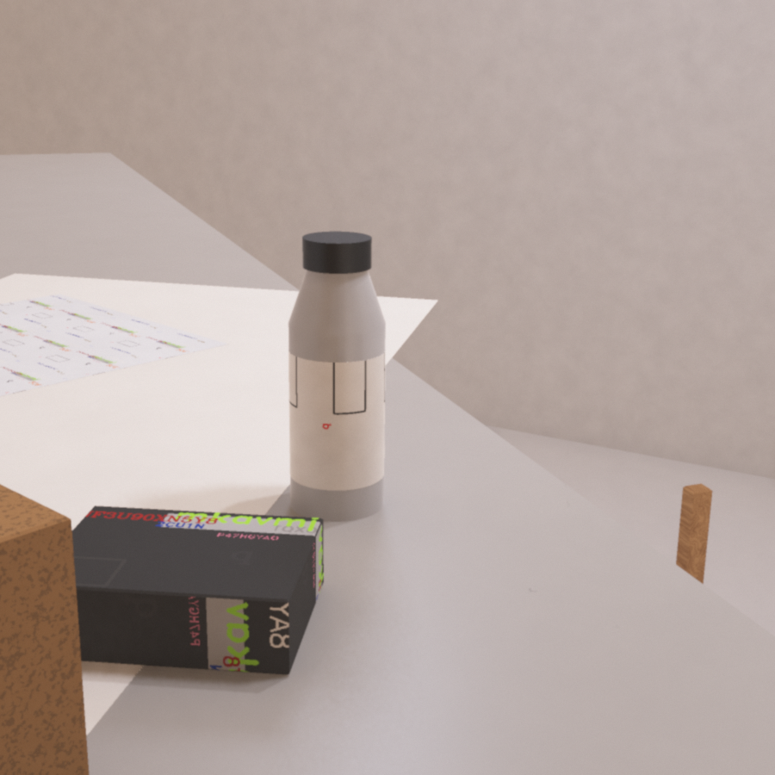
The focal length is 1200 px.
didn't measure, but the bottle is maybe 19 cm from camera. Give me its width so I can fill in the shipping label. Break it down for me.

Distance from the camera ≈ 52.5 cm
Endpoints: (288, 376), (384, 376)
Size in the image = 384 − 288 = 96 px
Actual size = distance from the camera × size in the image / focal length = 52.5 × 96 / 1200 = 4.2 cm
